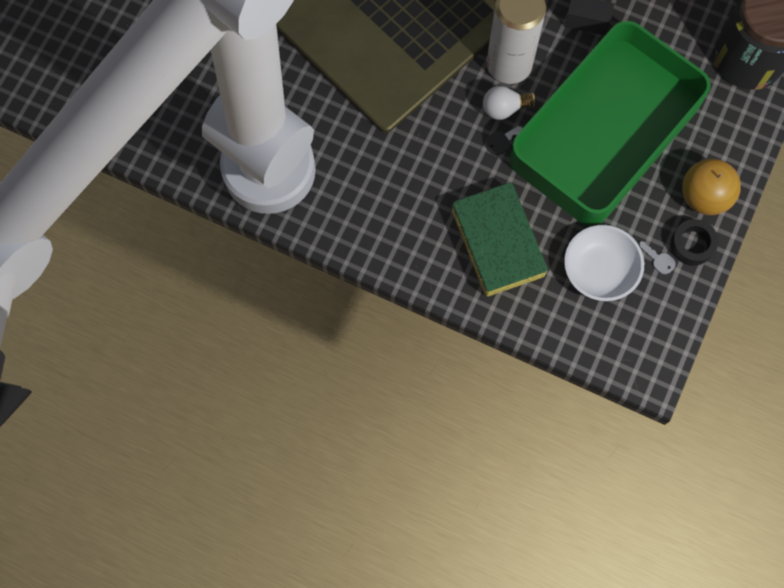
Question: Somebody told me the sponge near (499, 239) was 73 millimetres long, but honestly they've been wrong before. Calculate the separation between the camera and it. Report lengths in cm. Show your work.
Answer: Real size ≈ 11.2 cm
Endpoints: (481, 192), (517, 285)
Apparent size = √((517 − 481)² + (285 − 192)²) = 100 px
Focal length ≈ 1110 px
Depth = focal length × real size ÷ apparent size = 1110 × 11.2 ÷ 100 = 124.3 cm
